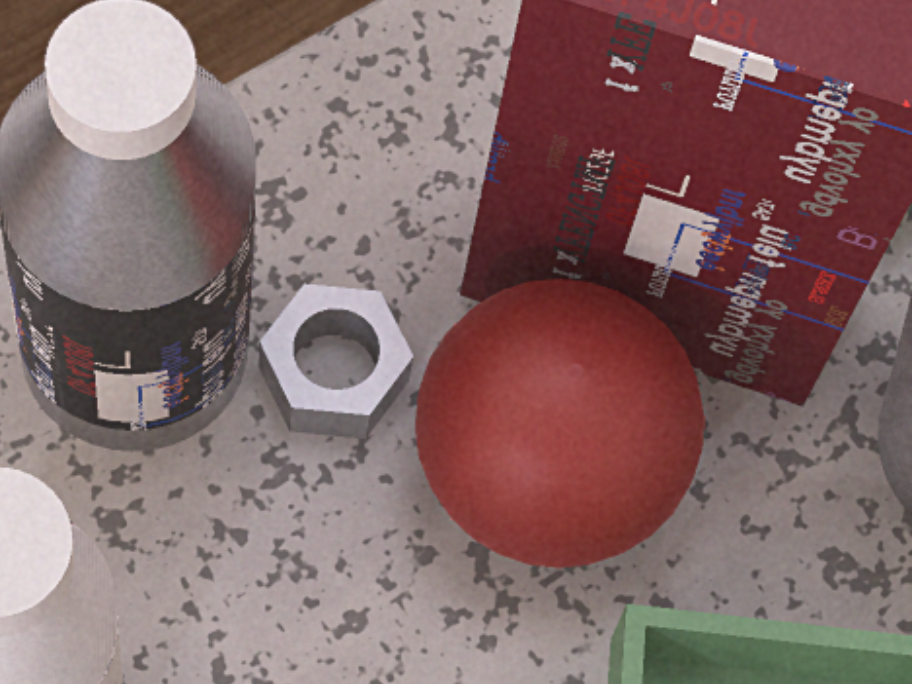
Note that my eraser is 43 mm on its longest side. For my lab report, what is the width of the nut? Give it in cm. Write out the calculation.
Depth ≈ 72.0 cm
Opposite edges: (260, 354), (410, 368)
Size in pixels = √((410 − 260)² + (368 − 354)²) = 151 px
Focal length ≈ 3010 px
Real size = depth × size in pixels ÷ focal length = 72.0 × 151 ÷ 3010 = 3.6 cm
